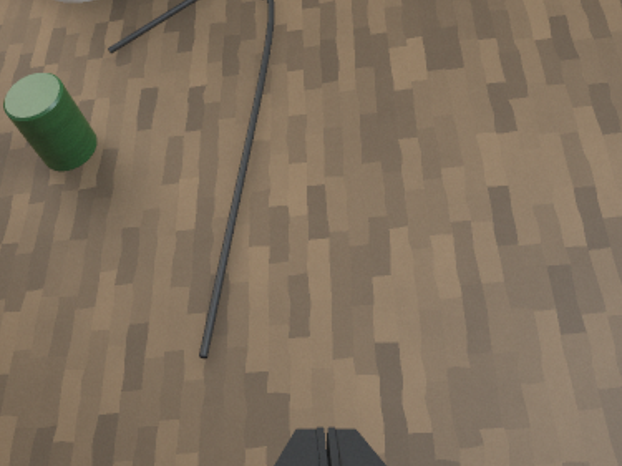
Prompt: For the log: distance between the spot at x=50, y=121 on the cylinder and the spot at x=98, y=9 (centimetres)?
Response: 13.3

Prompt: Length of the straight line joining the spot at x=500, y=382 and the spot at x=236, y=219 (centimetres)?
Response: 14.6

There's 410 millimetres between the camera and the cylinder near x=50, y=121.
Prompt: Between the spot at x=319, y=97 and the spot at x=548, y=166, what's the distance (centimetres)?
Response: 13.7

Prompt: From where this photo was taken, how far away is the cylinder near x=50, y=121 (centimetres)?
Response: 41

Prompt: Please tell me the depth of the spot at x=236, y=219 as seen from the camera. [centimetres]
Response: 41

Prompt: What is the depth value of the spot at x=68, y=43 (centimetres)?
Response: 50.6

